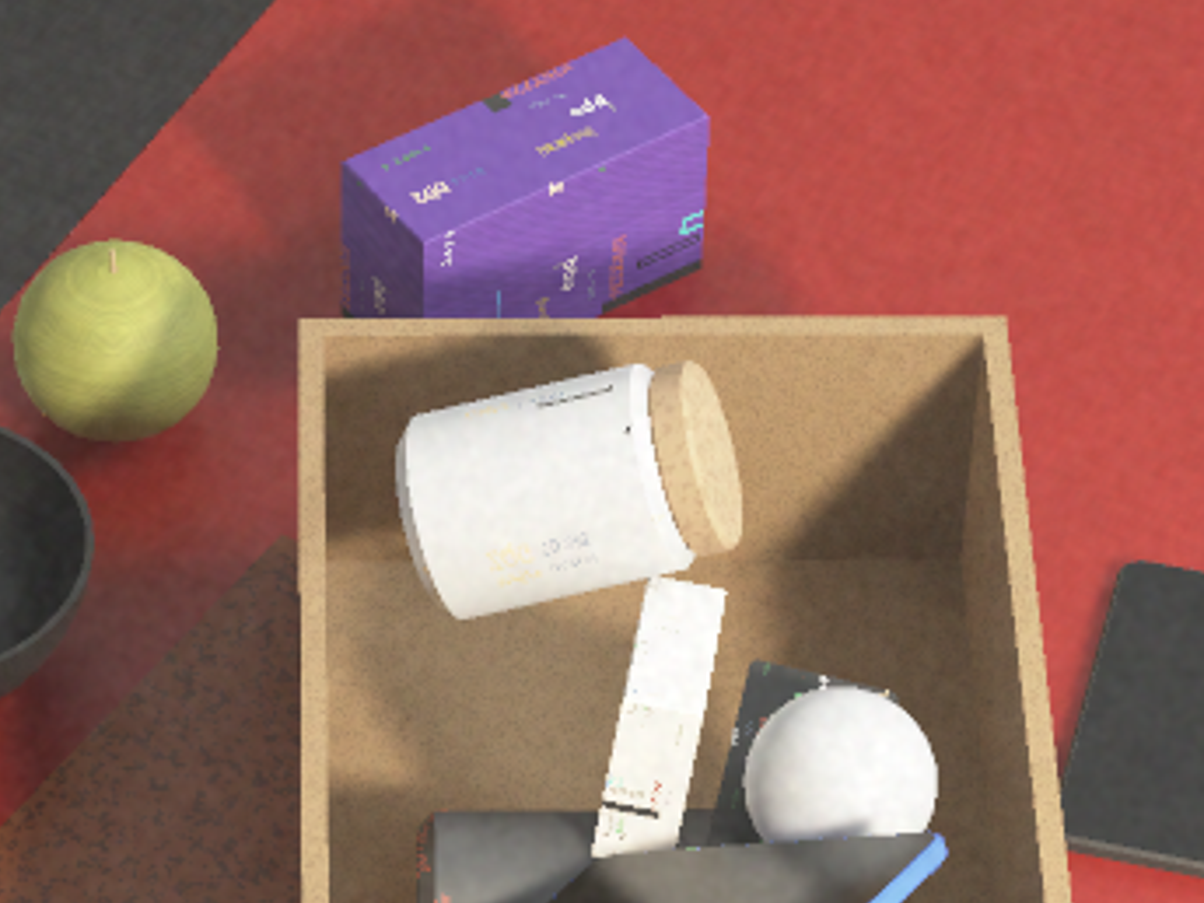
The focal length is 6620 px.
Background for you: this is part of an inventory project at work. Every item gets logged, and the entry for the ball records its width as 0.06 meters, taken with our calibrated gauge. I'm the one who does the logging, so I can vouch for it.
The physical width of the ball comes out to 0.06 meters.
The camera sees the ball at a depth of 2.18 meters.
